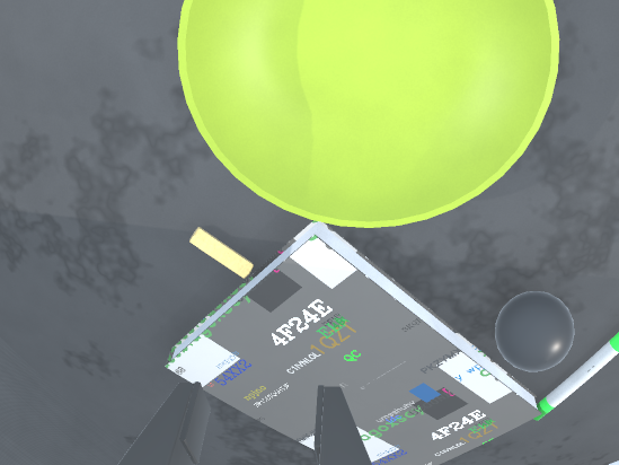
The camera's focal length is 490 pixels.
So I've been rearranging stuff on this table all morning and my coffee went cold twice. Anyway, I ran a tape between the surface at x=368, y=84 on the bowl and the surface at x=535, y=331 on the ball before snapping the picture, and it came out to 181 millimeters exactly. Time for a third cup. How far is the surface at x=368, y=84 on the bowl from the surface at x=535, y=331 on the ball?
181 millimeters
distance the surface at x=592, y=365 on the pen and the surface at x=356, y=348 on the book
201 millimeters
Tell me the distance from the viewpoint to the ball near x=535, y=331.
277 millimeters
